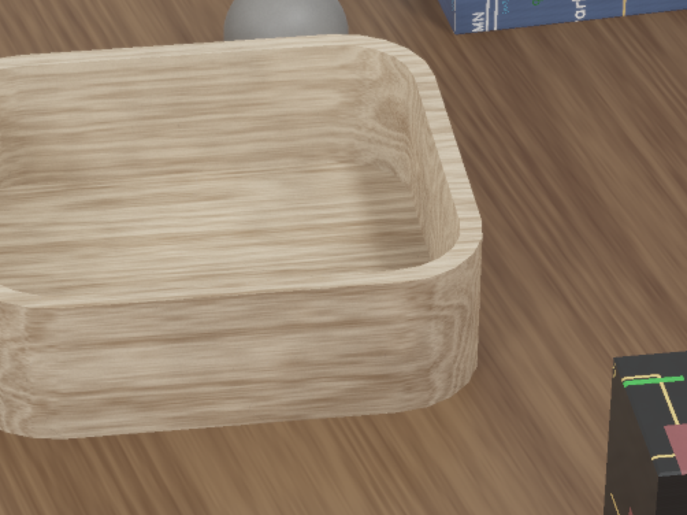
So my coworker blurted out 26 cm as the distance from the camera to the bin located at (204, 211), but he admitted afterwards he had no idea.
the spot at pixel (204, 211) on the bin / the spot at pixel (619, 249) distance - 16 cm
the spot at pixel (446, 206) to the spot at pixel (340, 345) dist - 8 cm
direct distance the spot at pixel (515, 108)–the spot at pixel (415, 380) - 21 cm
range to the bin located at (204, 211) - 156 cm
